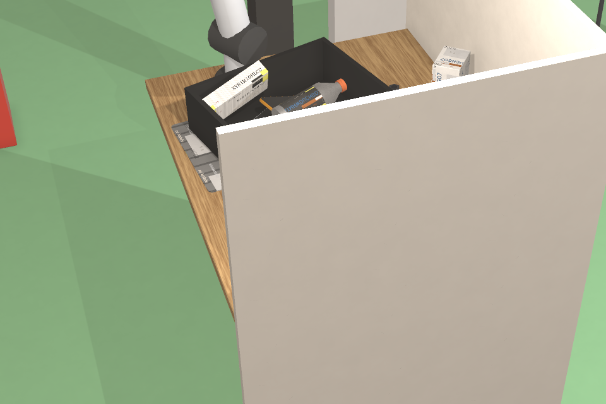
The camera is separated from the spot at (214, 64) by 4.4 meters.
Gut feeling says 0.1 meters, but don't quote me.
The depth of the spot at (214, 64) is 4.4 meters.
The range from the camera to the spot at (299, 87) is 2.7 meters.
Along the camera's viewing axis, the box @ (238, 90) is 2.5 meters out.
